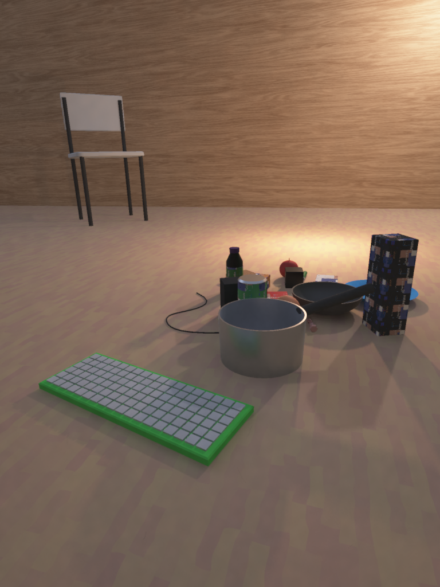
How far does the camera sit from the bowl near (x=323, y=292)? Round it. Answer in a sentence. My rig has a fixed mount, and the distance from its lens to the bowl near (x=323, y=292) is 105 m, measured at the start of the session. Roughly 105 centimetres. The 105 m figure must have the wrong number or unit.
